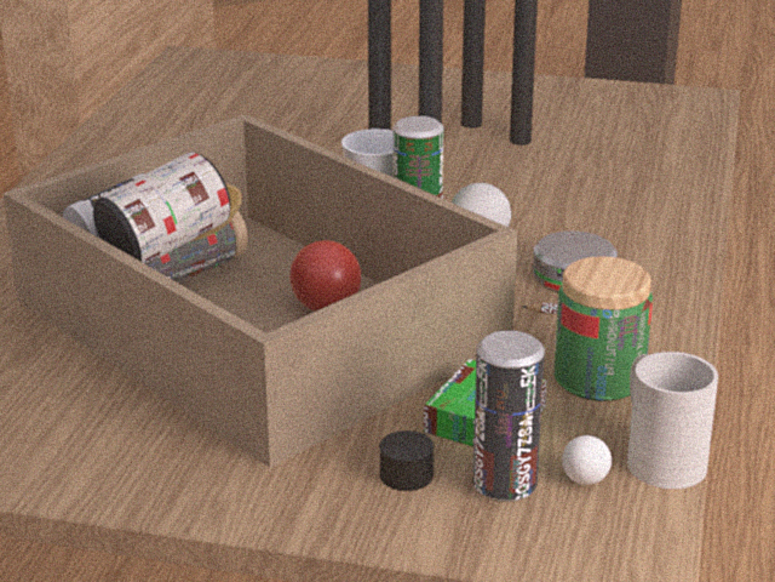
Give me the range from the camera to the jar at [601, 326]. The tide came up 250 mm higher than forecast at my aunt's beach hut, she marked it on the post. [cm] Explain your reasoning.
Actual span: about 12.8 cm
Endpoints: (599, 401), (607, 258)
Span in pixels = sqrt((607 - 599)^2 + (401 - 258)^2) = 143 px
Focal length: about 1510 px
Depth = focal length * actual span / span in pixels = 1510 * 12.8 / 143 = 135.2 cm
